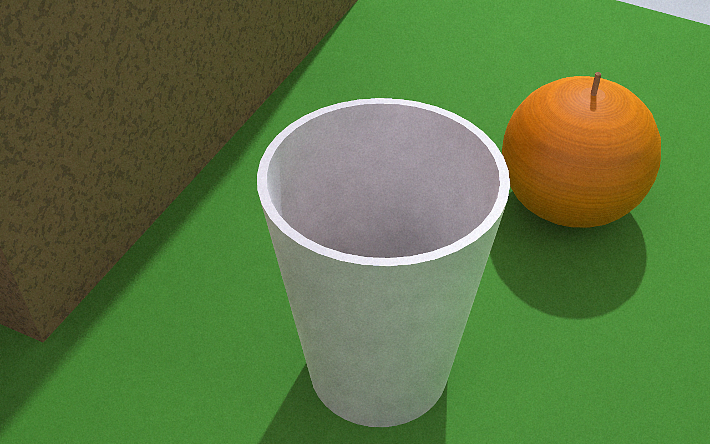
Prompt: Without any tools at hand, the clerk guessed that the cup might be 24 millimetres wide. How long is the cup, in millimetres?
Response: about 111 millimetres

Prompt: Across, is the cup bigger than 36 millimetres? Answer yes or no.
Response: yes

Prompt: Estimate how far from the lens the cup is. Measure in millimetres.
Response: about 305 millimetres

